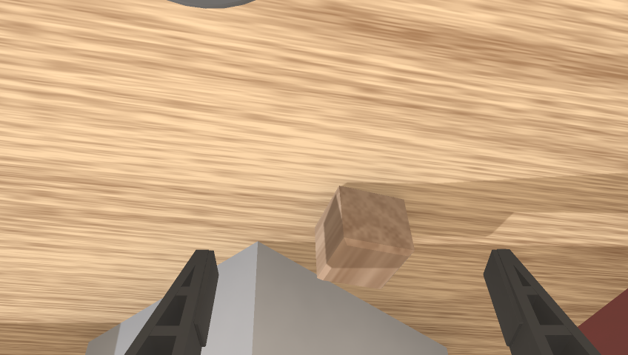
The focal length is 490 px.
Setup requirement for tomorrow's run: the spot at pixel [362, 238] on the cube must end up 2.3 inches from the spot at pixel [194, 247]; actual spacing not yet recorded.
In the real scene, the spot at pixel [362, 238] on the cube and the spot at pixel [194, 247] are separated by 2.5 inches, point to point.
